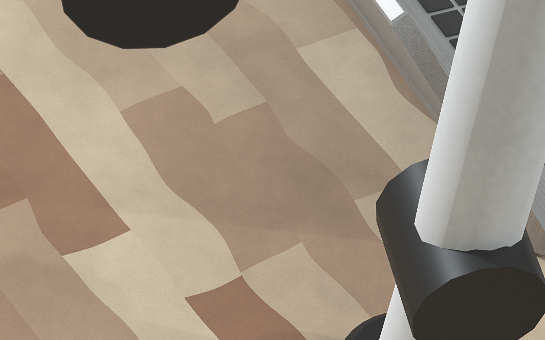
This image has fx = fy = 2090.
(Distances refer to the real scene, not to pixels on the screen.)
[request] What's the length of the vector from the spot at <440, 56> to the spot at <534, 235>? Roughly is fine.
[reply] 13 centimeters.
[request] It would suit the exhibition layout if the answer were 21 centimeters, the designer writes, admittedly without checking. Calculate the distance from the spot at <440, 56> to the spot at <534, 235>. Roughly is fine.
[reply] 13 centimeters.
